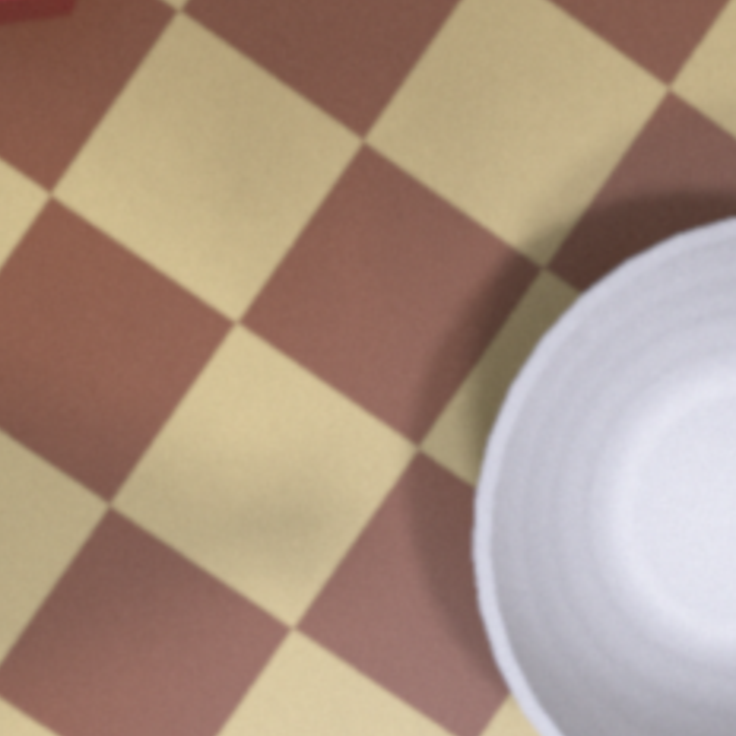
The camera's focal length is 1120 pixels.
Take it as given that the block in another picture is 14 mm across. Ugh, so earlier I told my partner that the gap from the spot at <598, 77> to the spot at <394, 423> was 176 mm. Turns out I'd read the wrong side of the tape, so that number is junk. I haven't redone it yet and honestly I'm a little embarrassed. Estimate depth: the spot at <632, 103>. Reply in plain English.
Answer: Estimated at 231 mm.
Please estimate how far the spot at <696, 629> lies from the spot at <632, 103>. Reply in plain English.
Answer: Just about 111 mm.
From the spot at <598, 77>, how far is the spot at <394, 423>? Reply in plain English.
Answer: Just about 84 mm.
